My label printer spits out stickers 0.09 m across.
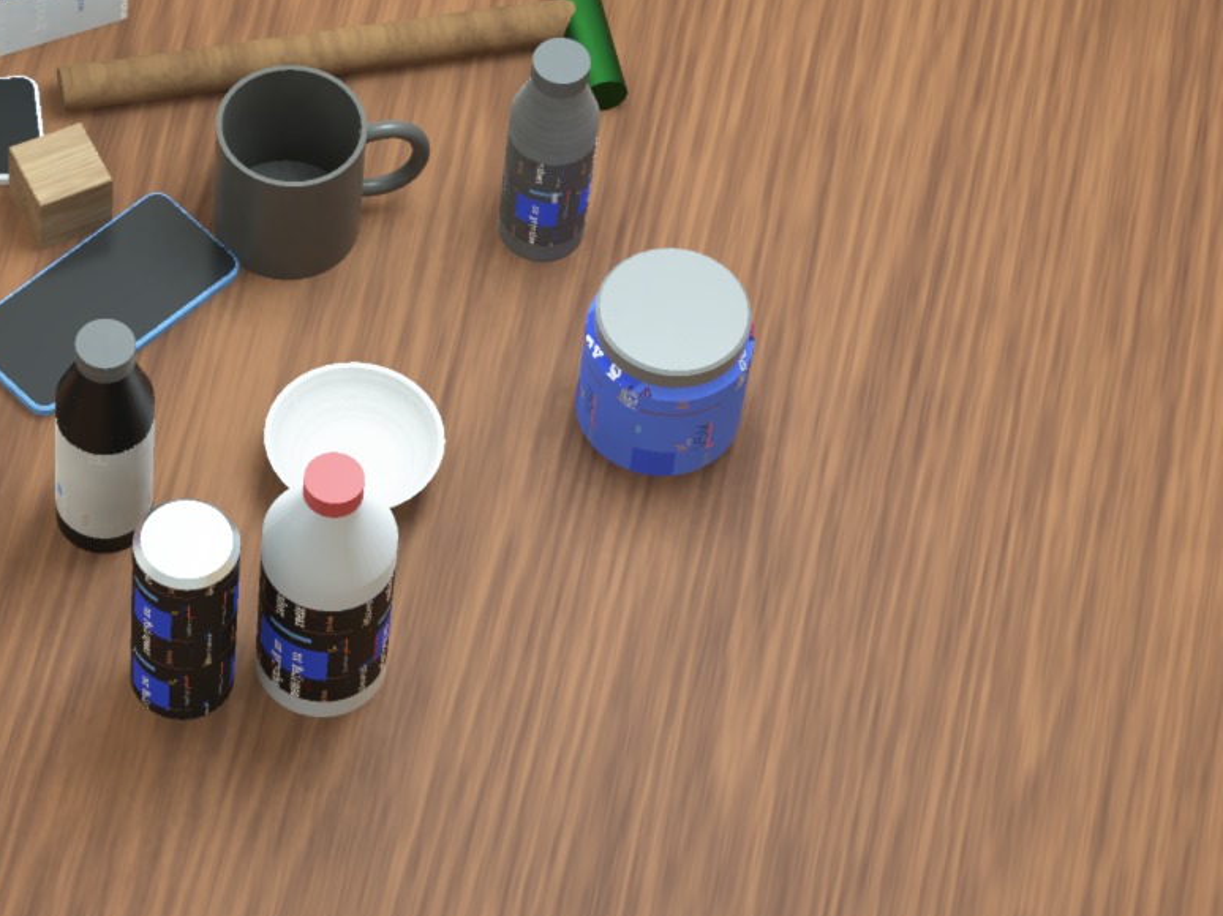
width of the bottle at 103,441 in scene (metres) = 0.05
